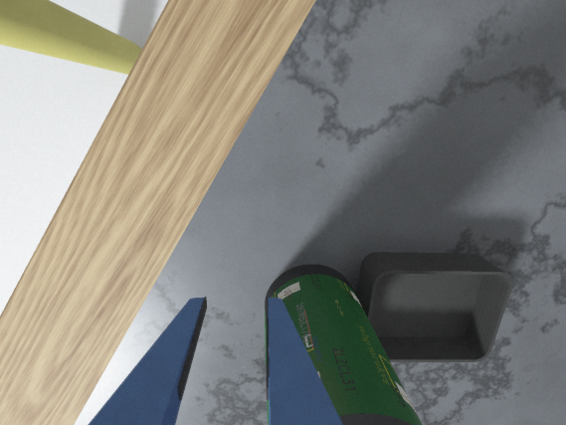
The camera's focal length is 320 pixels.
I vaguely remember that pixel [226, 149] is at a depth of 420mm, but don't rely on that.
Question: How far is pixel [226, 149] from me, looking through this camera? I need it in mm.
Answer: ~205mm

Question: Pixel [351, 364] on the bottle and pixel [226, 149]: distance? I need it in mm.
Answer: ~141mm

